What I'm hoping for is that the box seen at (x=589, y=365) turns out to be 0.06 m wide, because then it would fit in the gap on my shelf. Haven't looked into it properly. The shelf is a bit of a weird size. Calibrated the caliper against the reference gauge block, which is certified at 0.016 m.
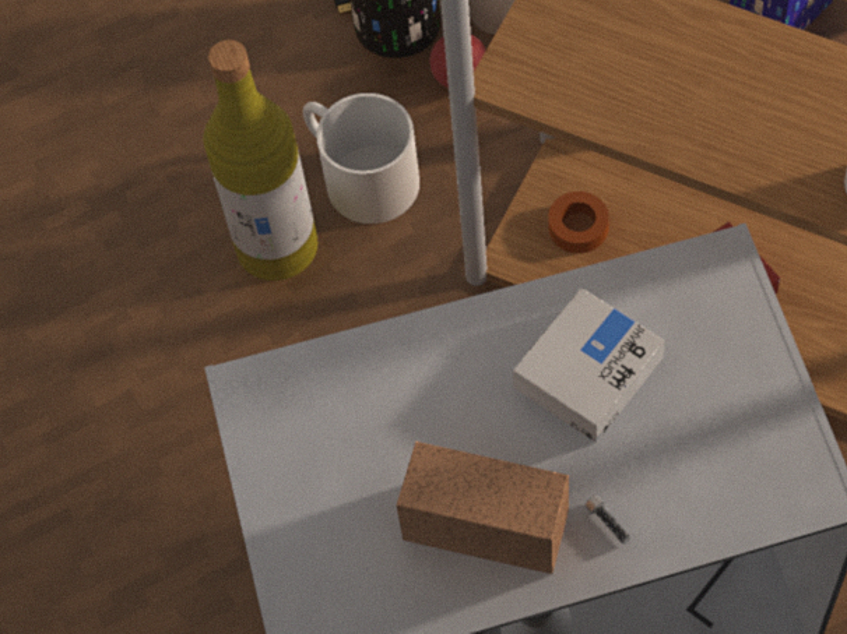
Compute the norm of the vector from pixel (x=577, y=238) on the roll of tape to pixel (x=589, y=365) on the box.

About 0.4 m

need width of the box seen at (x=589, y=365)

About 0.08 m

